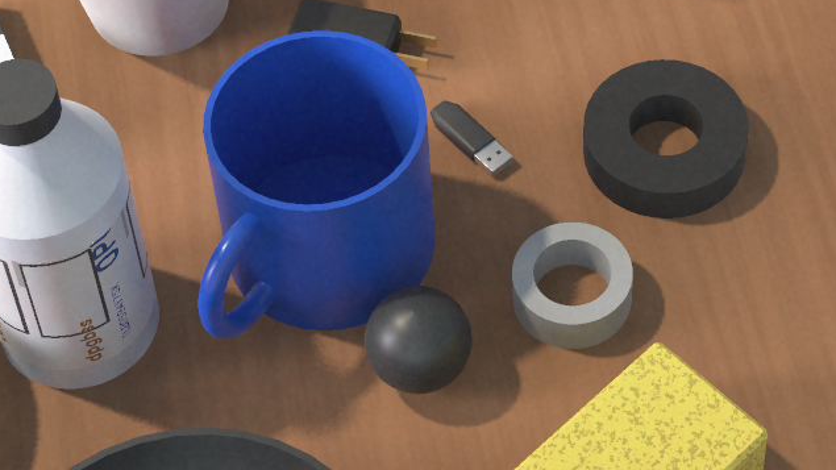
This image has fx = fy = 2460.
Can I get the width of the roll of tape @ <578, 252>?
It's about 4.8 centimetres across.
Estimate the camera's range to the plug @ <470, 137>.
The depth is 105.9 centimetres.
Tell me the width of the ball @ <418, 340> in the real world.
Looks like 4.2 centimetres.
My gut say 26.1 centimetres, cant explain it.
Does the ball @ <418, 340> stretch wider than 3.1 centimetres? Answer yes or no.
Yes
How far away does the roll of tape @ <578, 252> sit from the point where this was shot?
I'd estimate 102 centimetres.
